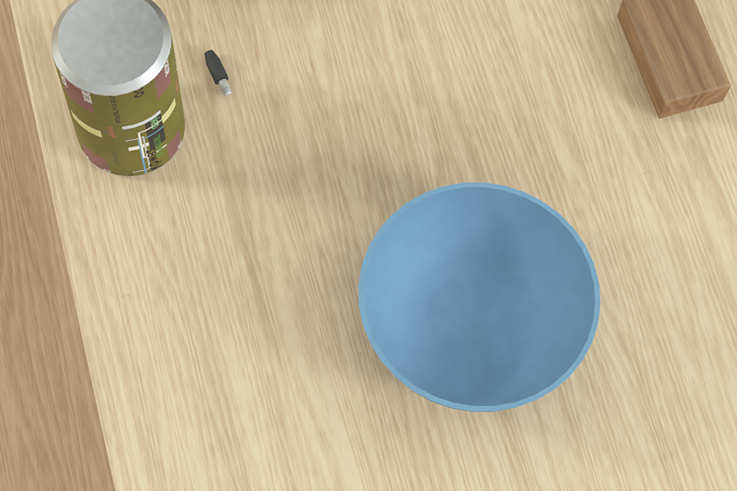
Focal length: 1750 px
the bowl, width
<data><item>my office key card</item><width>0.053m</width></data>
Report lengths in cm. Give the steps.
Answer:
Depth ≈ 98.2 cm
Edges: (358, 297), (599, 297)
Size in the image = 599 - 358 = 241 px
Actual size = depth * size in the image / focal length = 98.2 * 241 / 1750 = 13.5 cm
